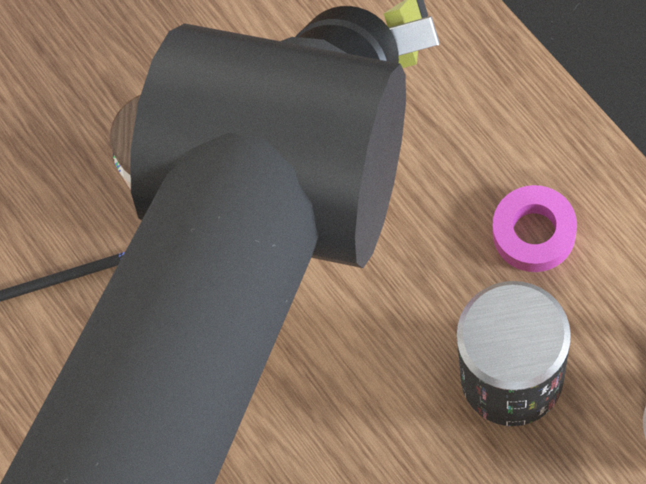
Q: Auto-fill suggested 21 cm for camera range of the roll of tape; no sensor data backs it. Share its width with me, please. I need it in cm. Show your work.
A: Distance from the camera ~ 107.7 cm
Edge pixels: (492, 225), (576, 231)
Span in the image = sqrt((576 - 492)**2 + (231 - 225)**2) = 84 px
Focal length ~ 1470 px
Physical span = distance from the camera * span in the image / focal length = 107.7 * 84 / 1470 = 6.2 cm
